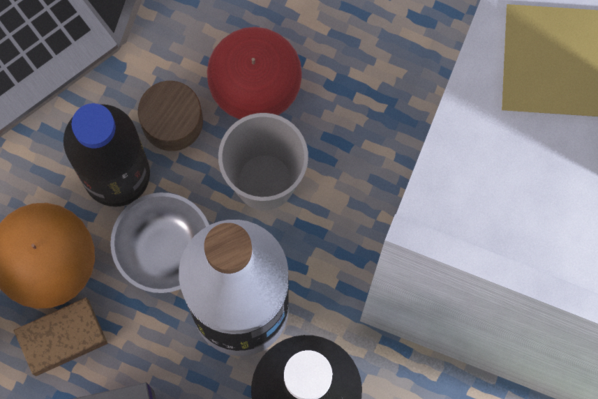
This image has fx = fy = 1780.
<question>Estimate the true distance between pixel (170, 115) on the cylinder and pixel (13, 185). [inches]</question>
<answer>5.6</answer>
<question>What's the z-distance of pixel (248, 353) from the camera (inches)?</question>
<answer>54.7</answer>
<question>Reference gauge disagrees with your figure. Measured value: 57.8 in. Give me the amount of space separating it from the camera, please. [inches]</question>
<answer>57.8</answer>
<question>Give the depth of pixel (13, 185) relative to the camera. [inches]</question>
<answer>59.5</answer>
